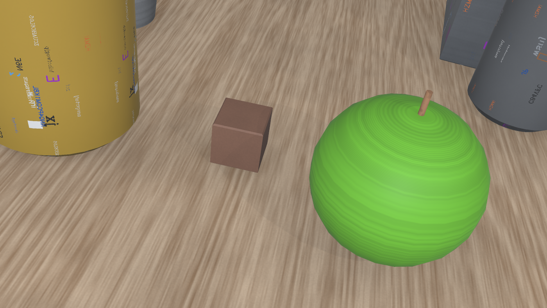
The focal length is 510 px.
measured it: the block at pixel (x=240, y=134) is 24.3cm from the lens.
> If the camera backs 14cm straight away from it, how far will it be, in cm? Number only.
38.3
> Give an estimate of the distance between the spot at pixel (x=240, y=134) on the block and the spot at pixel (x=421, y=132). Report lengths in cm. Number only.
9
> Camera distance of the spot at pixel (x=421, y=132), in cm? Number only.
18.6
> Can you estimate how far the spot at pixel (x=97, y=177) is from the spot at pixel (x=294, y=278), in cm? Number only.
10.4
